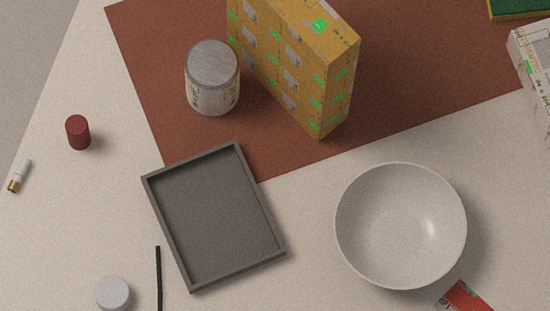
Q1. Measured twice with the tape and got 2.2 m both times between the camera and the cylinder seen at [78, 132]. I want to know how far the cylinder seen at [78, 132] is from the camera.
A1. 2.2 m

